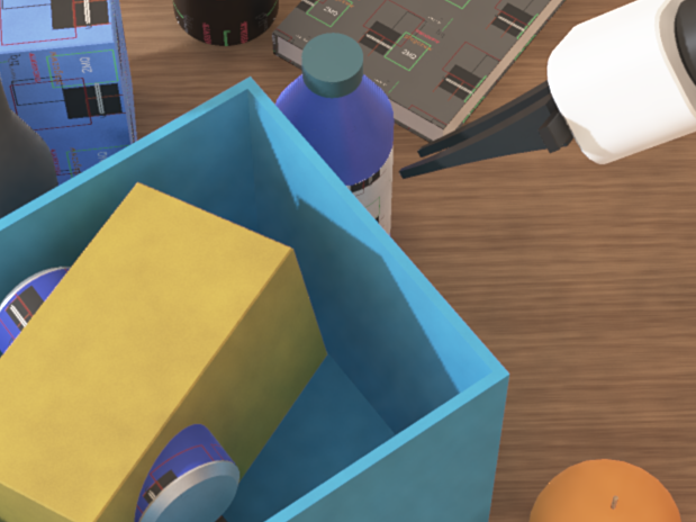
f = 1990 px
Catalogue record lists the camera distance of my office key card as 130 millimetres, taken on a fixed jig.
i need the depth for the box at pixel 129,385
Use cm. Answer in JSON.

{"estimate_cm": 86.4}

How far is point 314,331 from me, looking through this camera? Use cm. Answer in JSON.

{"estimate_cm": 94.2}

